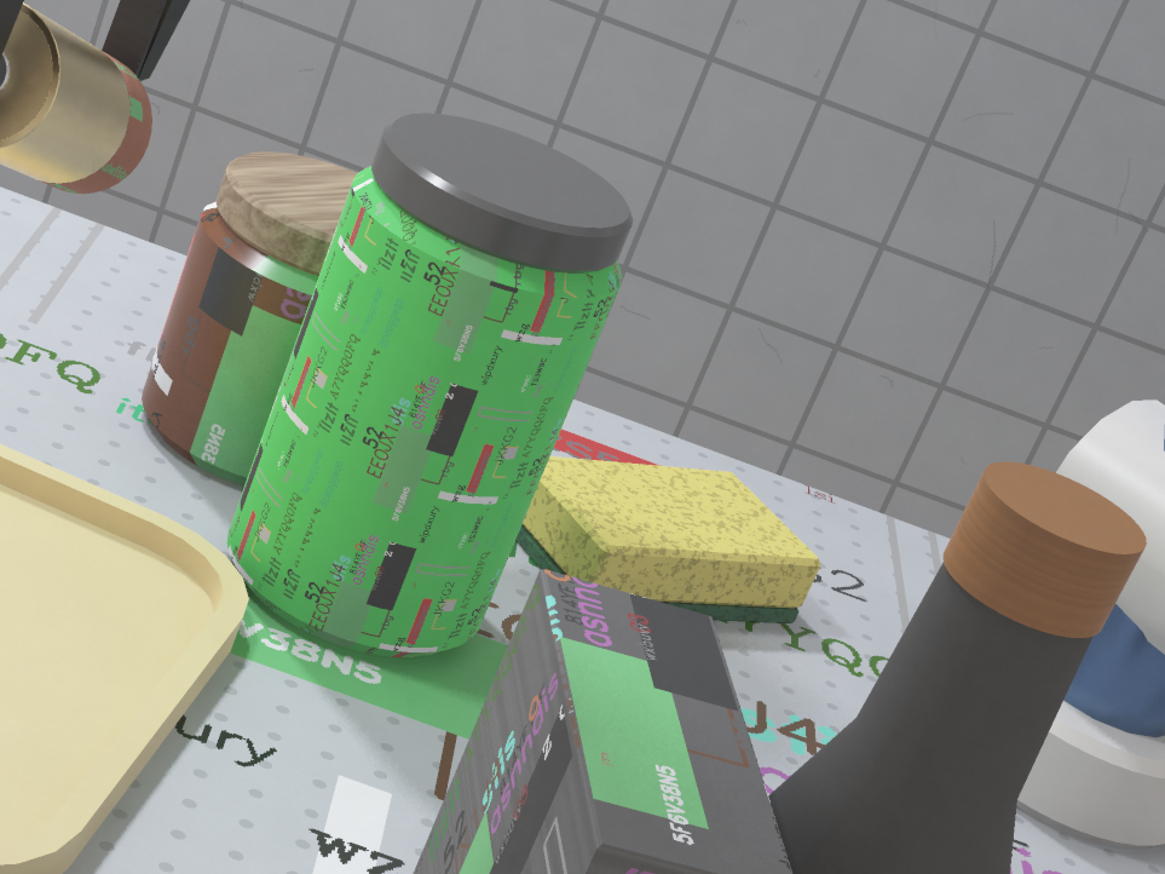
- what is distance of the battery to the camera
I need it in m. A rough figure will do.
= 0.43
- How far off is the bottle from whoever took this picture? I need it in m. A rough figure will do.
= 0.45
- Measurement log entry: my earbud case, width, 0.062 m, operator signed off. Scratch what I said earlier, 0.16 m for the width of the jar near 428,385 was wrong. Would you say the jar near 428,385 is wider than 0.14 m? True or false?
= false
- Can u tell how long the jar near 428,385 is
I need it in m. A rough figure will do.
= 0.17
